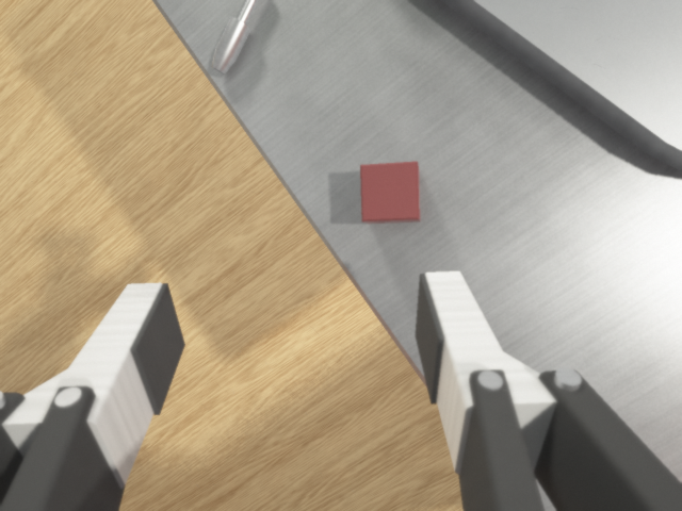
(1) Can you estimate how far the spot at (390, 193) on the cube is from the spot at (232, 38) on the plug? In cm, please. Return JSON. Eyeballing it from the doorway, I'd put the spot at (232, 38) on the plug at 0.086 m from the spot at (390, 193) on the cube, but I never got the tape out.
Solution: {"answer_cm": 8.8}
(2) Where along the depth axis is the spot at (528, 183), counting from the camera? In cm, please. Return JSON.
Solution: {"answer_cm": 16.8}
